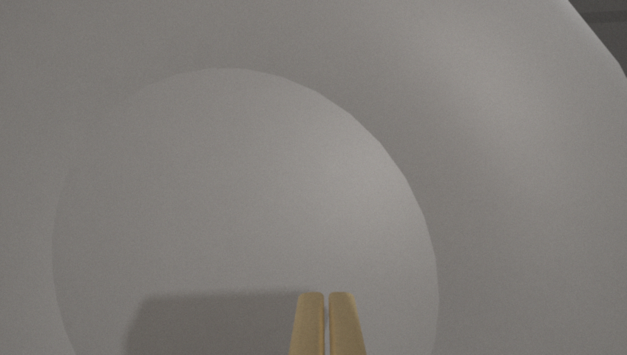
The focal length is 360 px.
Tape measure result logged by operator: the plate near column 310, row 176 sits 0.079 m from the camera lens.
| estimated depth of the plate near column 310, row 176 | 0.079 m |
